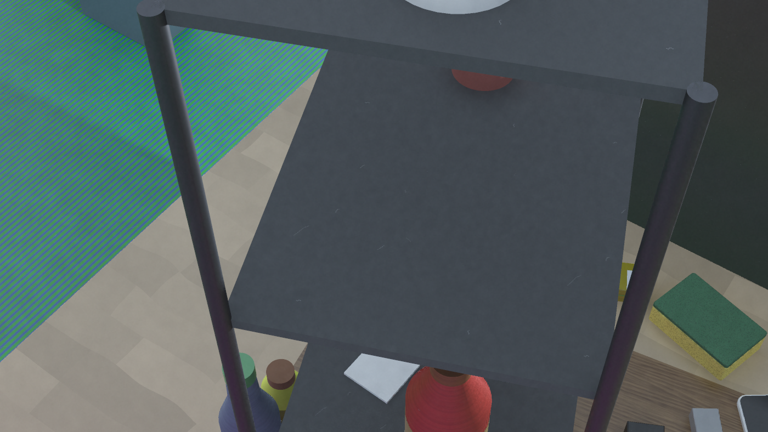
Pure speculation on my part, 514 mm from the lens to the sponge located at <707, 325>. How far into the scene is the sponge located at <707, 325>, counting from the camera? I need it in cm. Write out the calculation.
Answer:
Actual span ≈ 8.0 cm
Opposite edges: (684, 350), (728, 300)
Apparent span = √((728 - 684)² + (350 - 300)²) = 67 px
Focal length ≈ 1050 px
Distance from the camera = focal length · actual span / apparent span = 1050 · 8.0 / 67 = 125.4 cm
